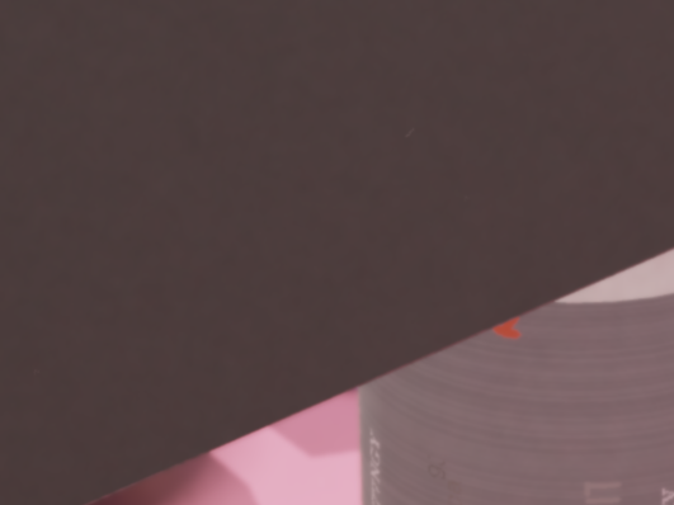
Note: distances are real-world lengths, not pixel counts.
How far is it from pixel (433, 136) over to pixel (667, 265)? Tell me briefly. roughly 8.2 centimetres
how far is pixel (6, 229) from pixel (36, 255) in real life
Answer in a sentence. They're about 0.5 centimetres apart.
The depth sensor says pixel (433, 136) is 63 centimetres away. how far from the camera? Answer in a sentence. It's 63 centimetres away.
